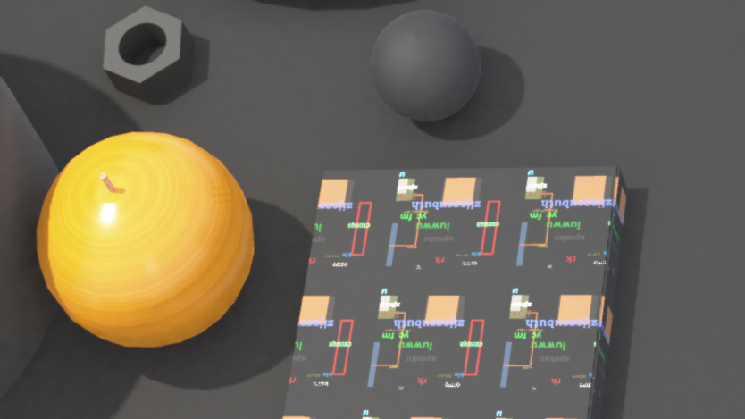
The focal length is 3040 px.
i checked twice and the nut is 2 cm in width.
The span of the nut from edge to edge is 2 cm.
